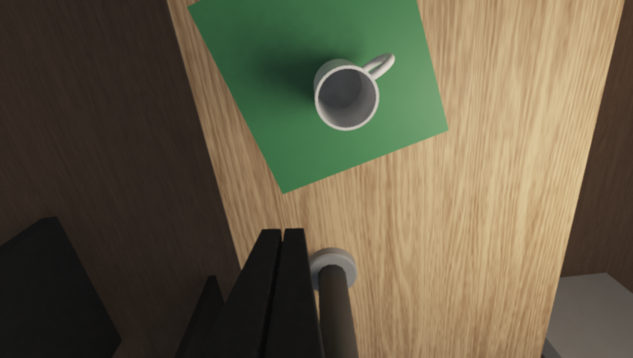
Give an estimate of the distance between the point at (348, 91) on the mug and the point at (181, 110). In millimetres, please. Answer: 903
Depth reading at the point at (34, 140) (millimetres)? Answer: 1195
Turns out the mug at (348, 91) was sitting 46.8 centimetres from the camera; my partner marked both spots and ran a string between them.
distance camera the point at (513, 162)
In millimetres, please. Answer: 525
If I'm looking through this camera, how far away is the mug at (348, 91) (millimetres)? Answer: 468
